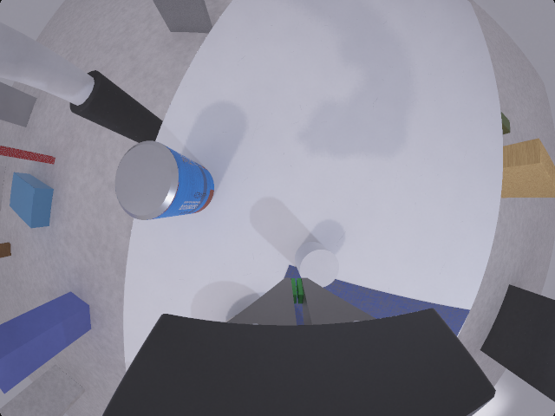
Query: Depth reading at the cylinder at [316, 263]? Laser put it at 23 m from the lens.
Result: 23 m can't be right. It looks like about 22.8 centimetres.
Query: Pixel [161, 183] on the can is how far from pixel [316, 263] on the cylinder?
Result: 17.4 centimetres.
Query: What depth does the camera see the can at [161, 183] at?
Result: 14.8 centimetres.
